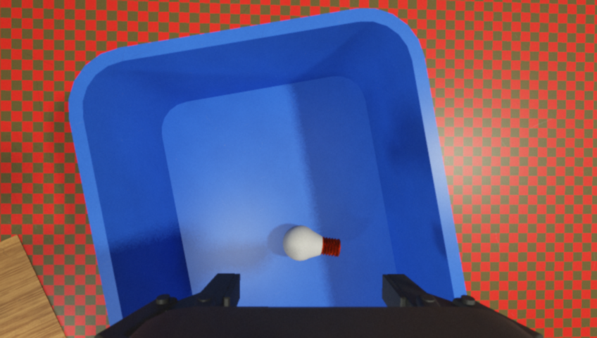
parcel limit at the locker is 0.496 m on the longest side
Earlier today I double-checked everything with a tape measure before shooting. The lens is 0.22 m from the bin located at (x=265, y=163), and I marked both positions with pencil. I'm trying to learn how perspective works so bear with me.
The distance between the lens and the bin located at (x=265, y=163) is 0.22 m.
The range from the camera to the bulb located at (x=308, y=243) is 0.197 m.
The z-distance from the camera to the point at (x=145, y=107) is 0.185 m.
